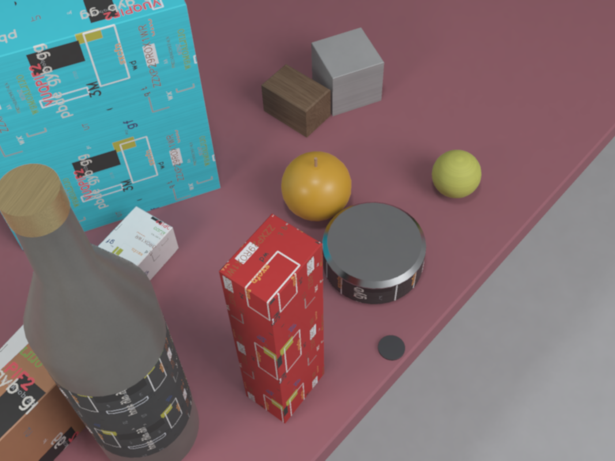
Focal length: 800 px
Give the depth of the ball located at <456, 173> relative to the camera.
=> 69.3 centimetres
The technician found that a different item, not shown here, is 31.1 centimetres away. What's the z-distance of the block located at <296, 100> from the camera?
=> 74.5 centimetres
